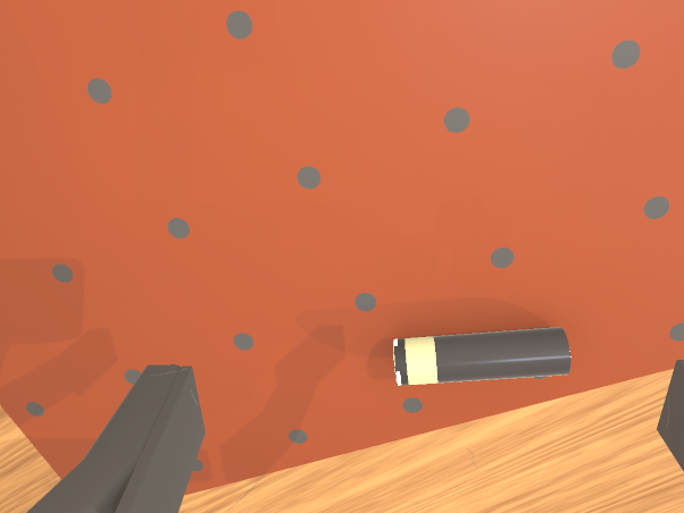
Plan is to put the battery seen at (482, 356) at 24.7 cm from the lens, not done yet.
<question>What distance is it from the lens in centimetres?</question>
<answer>approx. 21 cm</answer>
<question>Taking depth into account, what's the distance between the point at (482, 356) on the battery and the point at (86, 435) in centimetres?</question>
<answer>approx. 18.8 cm</answer>
